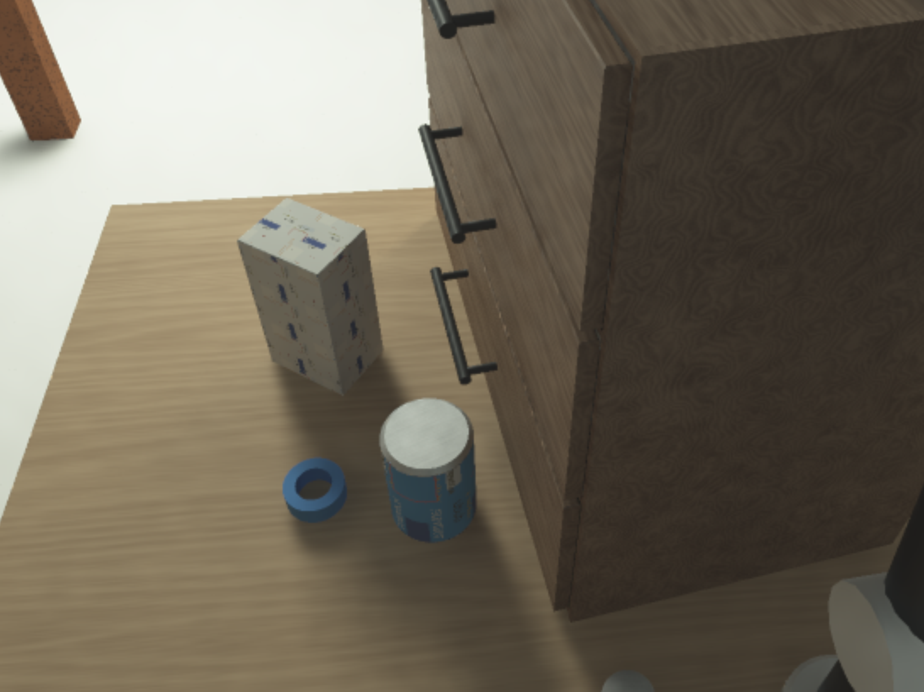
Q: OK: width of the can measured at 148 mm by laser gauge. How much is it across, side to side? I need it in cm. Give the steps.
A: Actual span ≈ 14.8 cm, as given
No estimate is needed, so the answer is 14.8 cm.
